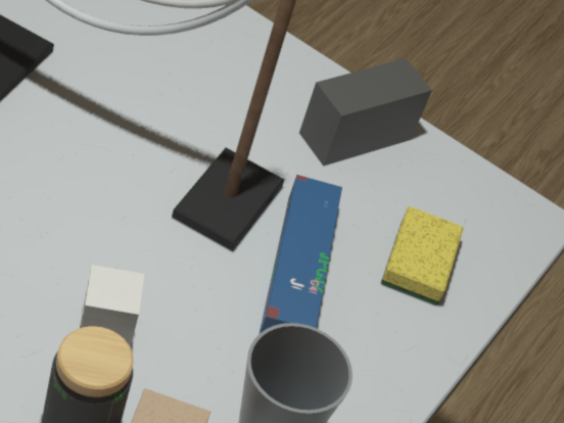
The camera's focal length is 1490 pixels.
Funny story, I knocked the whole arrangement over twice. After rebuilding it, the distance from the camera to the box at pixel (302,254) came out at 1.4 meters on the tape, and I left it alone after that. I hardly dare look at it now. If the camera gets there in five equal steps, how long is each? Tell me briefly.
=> It works out to 0.28 meters.
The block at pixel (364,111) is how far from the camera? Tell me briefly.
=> It's 1.5 meters away.
